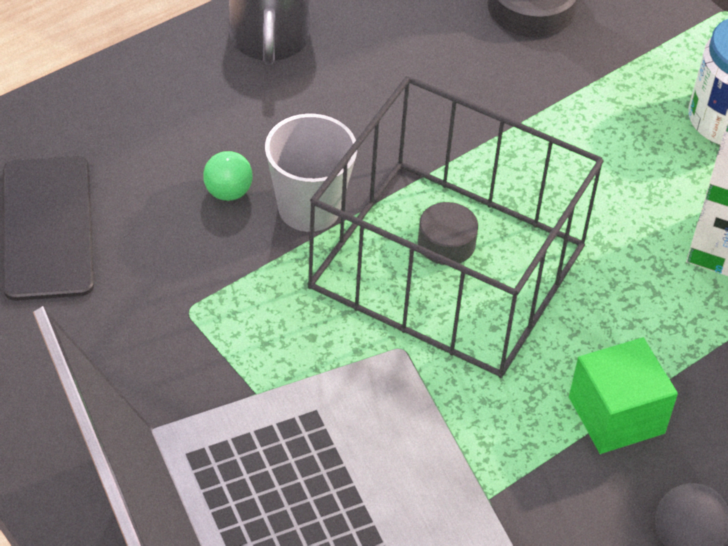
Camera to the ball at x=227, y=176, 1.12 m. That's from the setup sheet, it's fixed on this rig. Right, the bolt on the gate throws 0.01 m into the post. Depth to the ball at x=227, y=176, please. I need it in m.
1.12 m
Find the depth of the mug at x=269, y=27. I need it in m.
1.18 m
